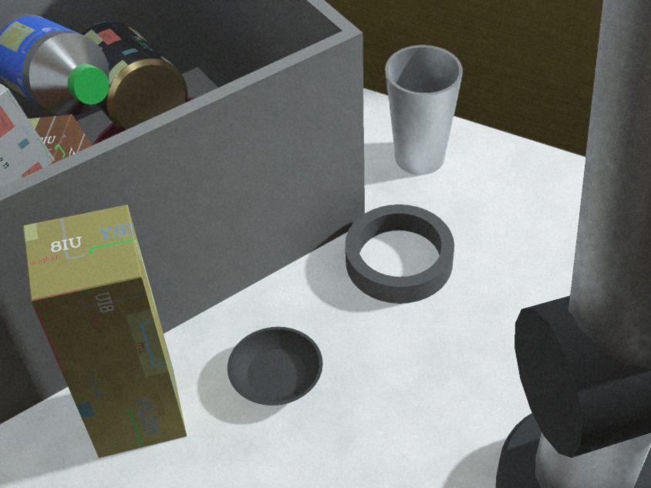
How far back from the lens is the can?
Roughly 87.8 centimetres.
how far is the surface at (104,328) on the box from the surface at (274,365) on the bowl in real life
~20 centimetres
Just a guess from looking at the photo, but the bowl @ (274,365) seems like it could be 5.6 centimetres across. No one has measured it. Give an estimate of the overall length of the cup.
around 12.4 centimetres
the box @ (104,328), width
I'd estimate 7.4 centimetres.
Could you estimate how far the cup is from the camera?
Roughly 93.5 centimetres.
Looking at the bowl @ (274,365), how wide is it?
Somewhere near 7.9 centimetres.
